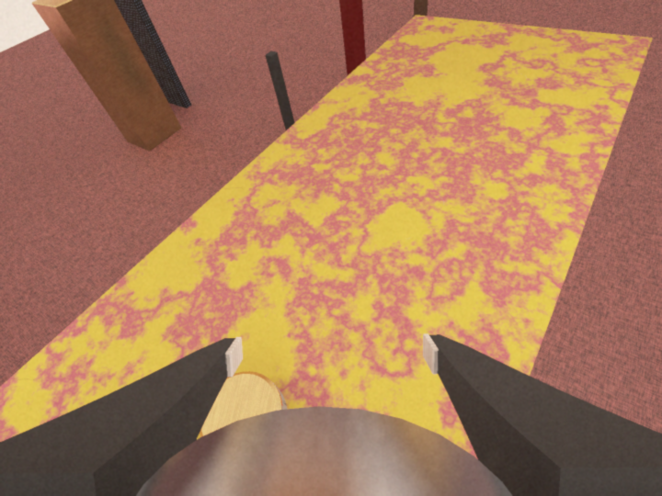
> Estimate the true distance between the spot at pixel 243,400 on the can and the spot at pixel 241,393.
0.8 cm
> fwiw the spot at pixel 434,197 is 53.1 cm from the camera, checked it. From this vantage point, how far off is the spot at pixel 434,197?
53.1 cm
